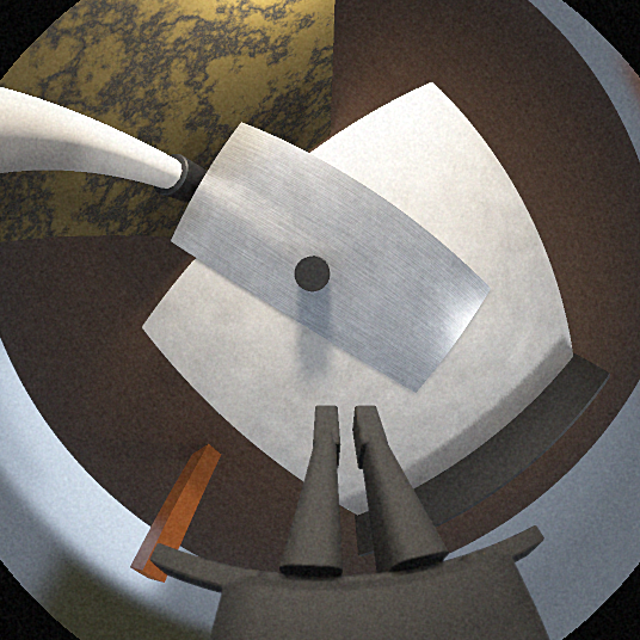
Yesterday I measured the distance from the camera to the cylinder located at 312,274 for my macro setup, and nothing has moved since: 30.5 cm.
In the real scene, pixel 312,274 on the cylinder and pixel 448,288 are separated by 22.1 cm, point to point.
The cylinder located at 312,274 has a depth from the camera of 30.5 cm.
